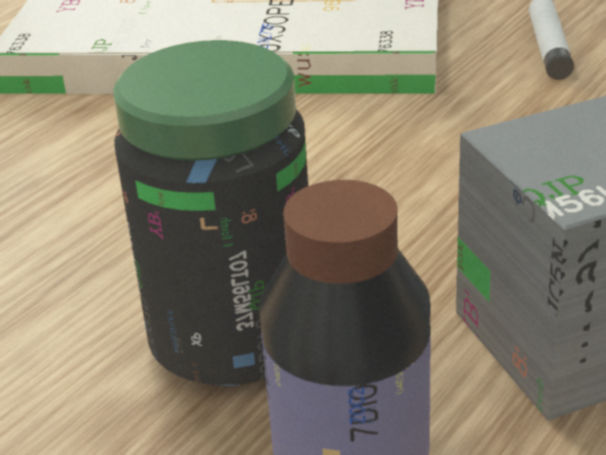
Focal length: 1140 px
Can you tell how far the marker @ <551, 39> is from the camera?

57.4 cm.

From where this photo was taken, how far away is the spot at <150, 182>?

34.5 cm.

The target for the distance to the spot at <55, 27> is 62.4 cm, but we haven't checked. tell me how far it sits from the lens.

59.8 cm.

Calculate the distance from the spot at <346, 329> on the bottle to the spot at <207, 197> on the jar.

7.1 cm.

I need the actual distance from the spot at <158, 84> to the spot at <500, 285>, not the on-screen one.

12.9 cm.

